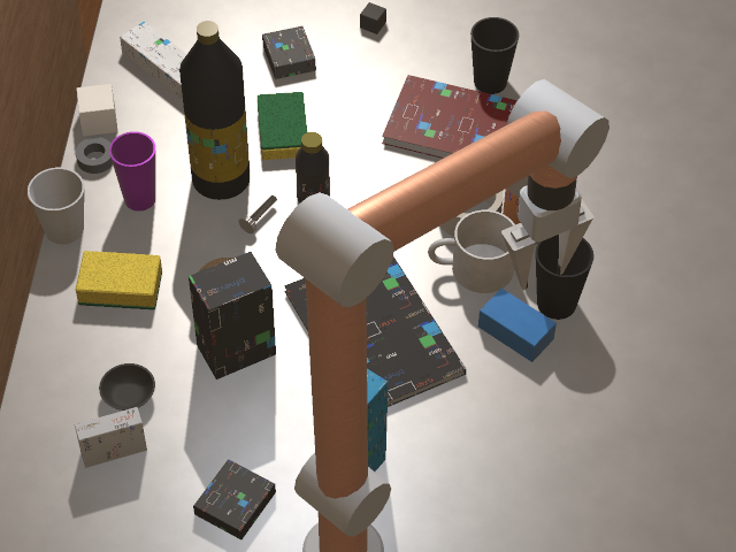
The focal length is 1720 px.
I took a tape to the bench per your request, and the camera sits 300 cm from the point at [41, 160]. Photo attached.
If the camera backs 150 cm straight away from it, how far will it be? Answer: That comes to 450 cm.
